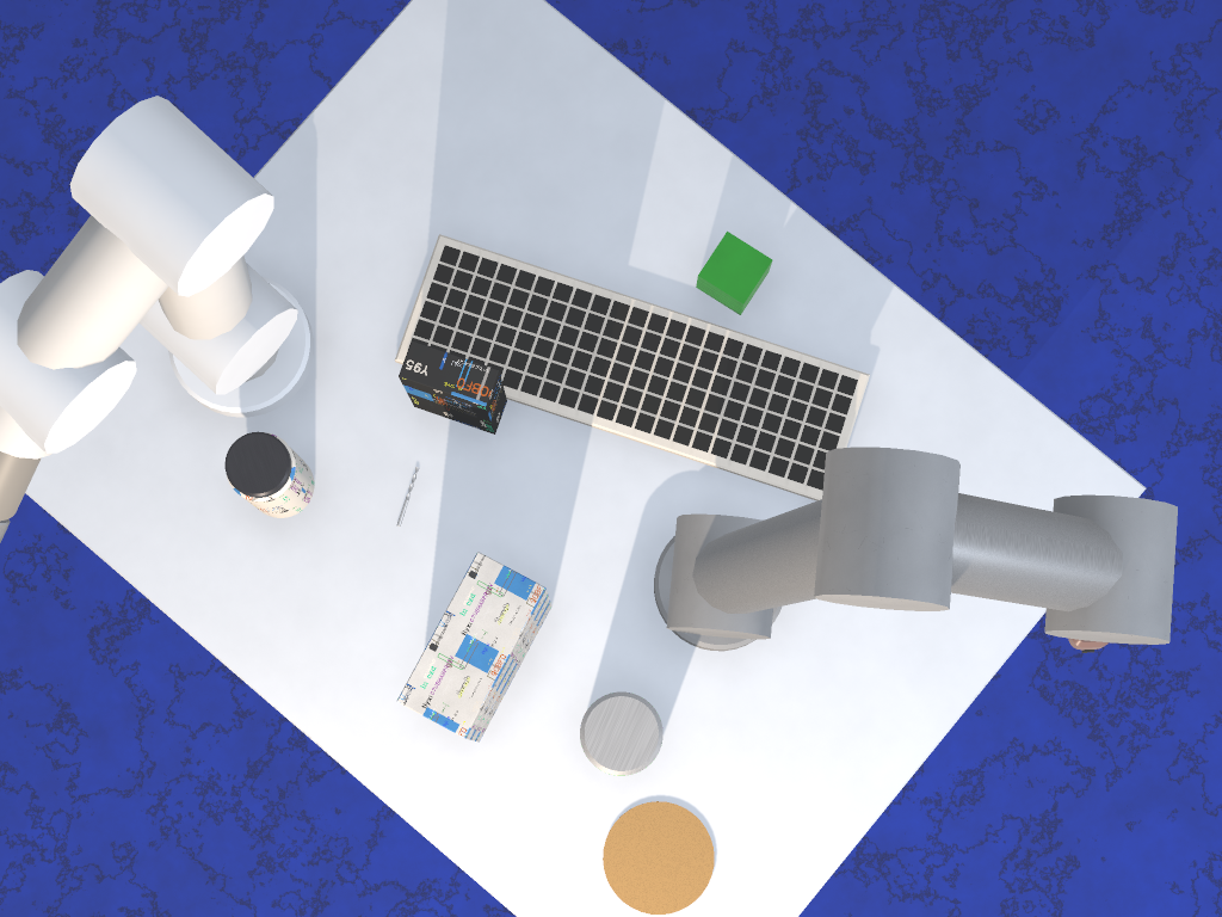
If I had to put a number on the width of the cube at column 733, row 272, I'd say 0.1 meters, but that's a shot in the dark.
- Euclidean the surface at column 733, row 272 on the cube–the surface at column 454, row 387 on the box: 0.31 meters
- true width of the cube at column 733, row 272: 0.05 meters
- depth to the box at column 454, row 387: 1.94 meters
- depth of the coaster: 2.04 meters
